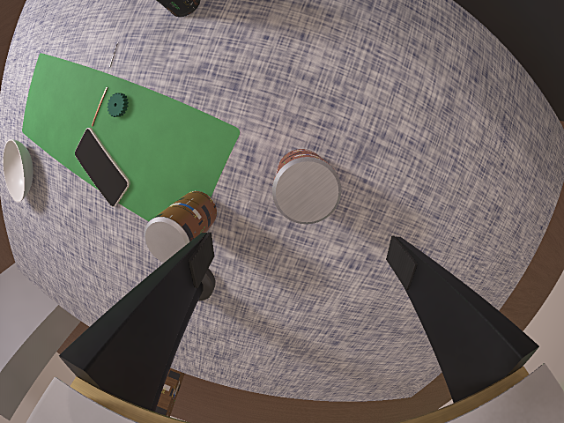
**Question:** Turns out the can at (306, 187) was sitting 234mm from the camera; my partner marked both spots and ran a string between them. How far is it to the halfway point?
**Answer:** 117mm.

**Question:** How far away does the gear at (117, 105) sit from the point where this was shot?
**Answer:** About 288mm.

